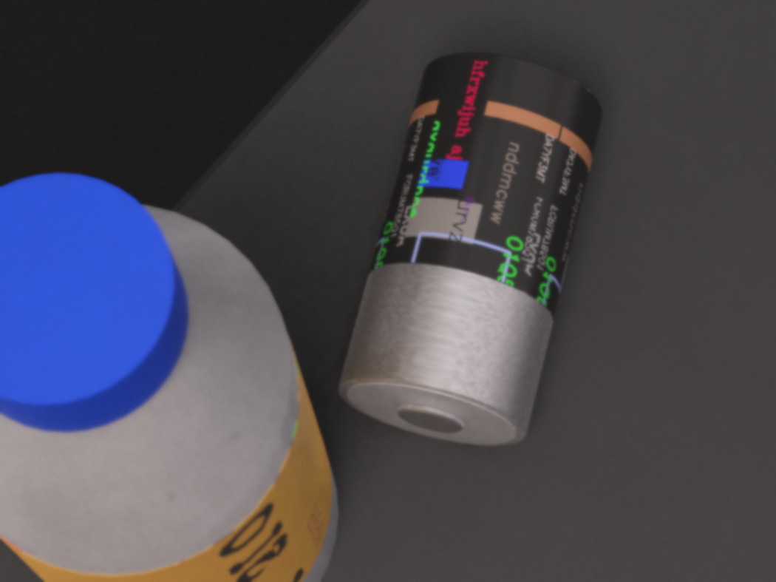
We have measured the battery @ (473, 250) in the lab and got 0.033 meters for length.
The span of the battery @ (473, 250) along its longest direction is 0.033 meters.
